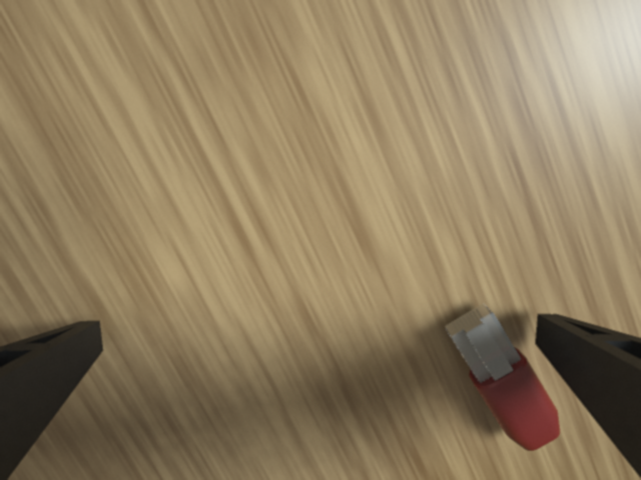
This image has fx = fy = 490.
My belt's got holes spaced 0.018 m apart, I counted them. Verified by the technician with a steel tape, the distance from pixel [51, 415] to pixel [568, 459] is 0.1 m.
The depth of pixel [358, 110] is 0.09 m.
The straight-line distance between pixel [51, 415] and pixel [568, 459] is 0.1 m.
